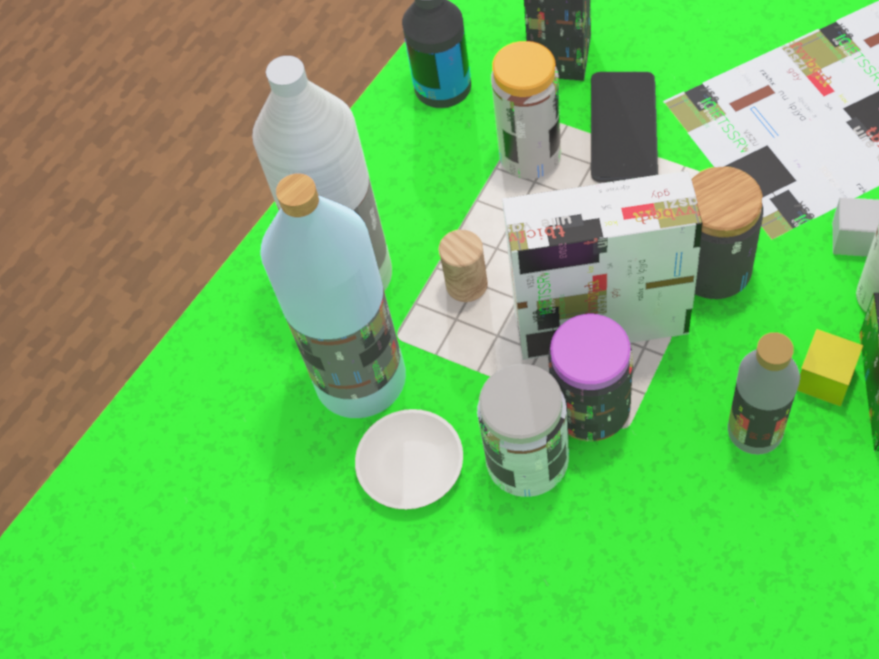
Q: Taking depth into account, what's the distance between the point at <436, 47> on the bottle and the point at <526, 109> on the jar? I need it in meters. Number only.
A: 0.14
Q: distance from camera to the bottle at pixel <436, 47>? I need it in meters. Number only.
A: 1.34
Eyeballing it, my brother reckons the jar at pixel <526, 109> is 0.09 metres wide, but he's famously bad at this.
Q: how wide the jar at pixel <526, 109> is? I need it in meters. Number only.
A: 0.06
